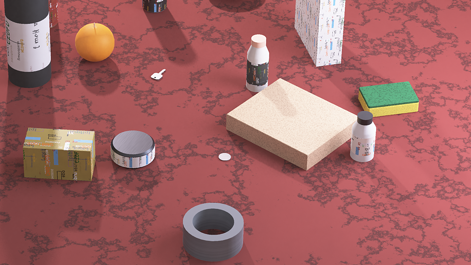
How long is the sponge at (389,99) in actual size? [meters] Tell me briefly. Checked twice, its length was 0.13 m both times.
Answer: 0.13 m.
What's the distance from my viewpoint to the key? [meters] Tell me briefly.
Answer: That's 4.32 m.
